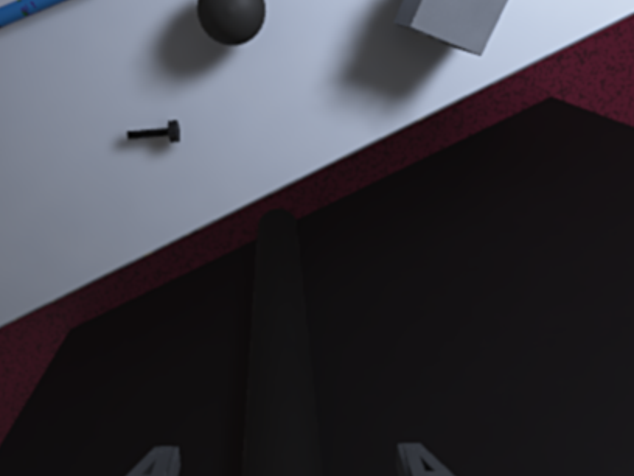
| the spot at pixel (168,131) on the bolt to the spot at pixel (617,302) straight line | 51.3 centimeters. |
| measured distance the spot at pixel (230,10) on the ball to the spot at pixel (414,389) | 48.1 centimeters. |
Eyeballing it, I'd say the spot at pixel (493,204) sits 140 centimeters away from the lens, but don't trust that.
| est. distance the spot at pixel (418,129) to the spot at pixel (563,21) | 82.4 centimeters. |
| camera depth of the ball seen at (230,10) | 28.8 centimeters. |
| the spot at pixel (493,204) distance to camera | 89.4 centimeters. |
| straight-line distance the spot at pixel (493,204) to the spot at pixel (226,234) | 59 centimeters. |
